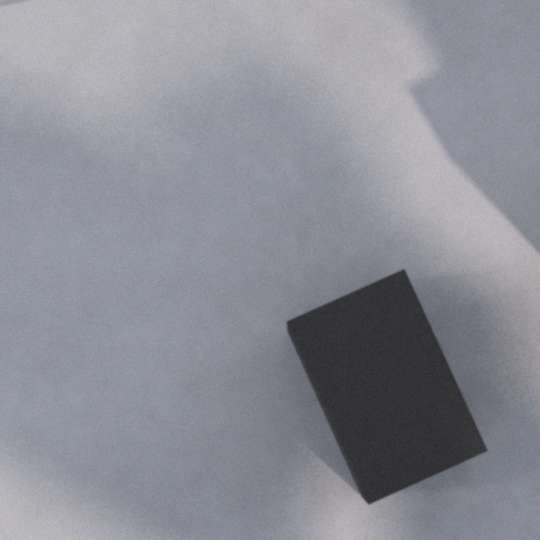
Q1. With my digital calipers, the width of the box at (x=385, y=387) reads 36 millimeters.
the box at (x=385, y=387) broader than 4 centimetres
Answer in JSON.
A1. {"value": false}

